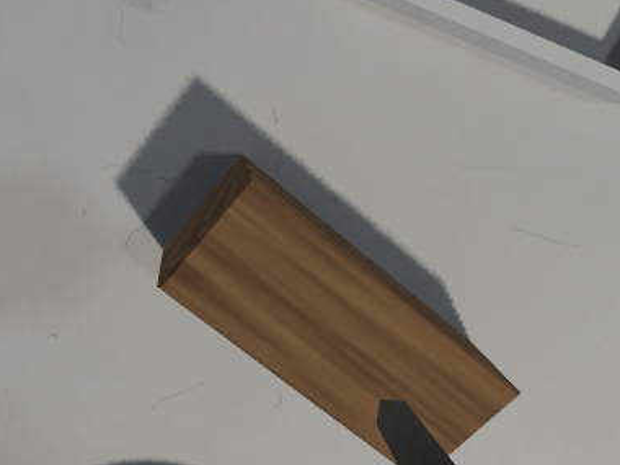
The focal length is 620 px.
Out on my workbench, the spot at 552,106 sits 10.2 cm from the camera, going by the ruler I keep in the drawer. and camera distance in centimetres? 10.2 cm
